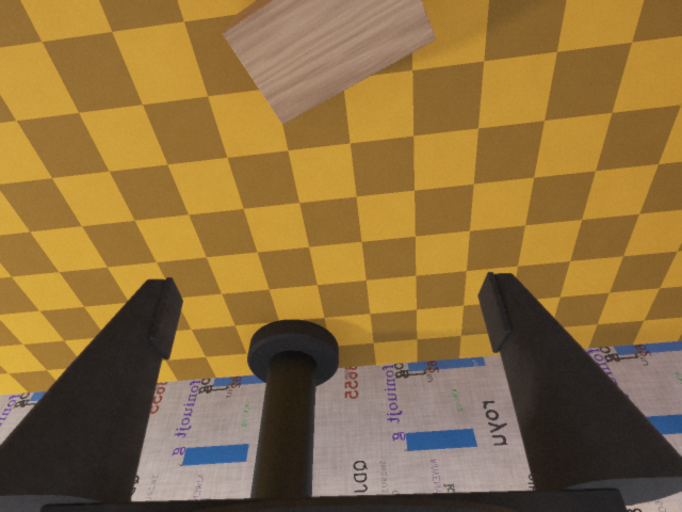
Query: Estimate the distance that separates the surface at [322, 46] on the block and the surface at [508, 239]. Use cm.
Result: roughly 22 cm
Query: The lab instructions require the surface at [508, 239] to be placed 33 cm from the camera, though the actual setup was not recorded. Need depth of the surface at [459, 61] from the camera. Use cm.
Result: roughly 27 cm
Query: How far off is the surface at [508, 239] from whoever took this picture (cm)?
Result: roughly 36 cm
